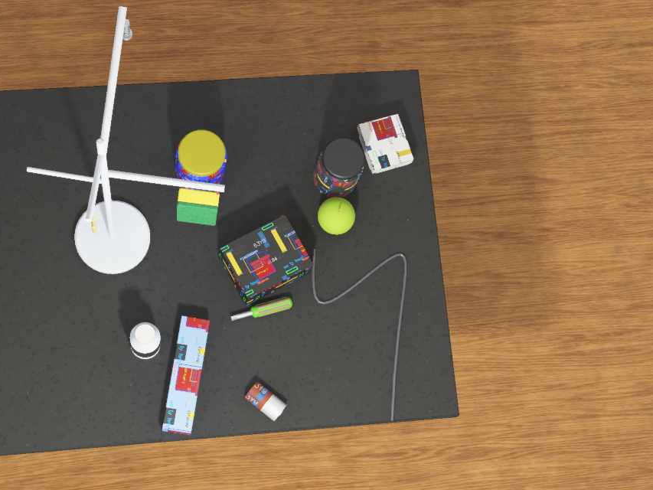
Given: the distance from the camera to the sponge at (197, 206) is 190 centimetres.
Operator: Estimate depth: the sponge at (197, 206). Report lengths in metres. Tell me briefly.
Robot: Using the given value, 1.9 meters.
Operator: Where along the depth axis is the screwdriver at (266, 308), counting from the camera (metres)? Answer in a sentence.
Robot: The depth is 2.21 meters.
